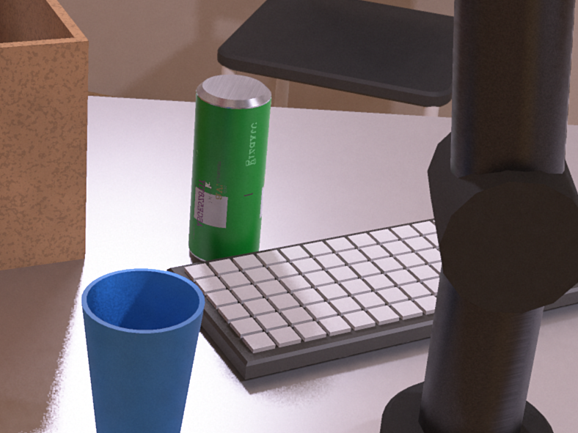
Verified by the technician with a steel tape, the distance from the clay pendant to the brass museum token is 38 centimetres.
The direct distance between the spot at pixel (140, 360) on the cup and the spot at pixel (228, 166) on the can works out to 24.3 centimetres.
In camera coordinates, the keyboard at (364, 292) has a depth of 99.6 centimetres.
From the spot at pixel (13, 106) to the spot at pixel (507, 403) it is 39.2 centimetres.
